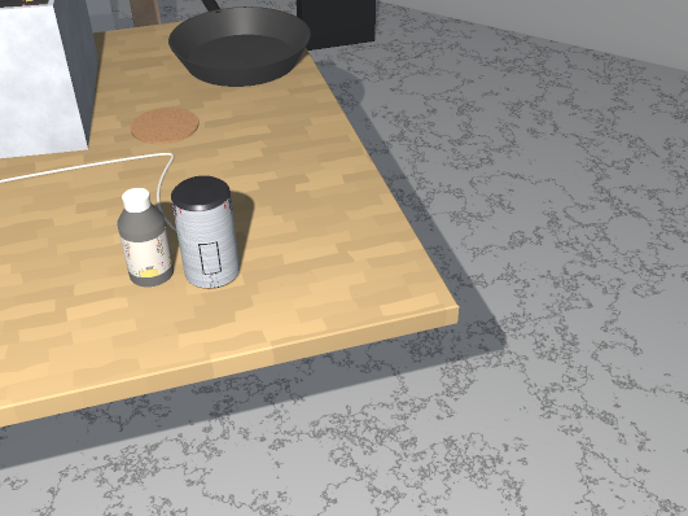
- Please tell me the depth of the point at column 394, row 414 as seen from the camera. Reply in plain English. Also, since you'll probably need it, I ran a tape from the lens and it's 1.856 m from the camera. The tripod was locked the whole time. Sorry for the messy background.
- It's 1.856 m away.
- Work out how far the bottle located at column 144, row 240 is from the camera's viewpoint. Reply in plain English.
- The camera is 0.864 m from the bottle located at column 144, row 240.
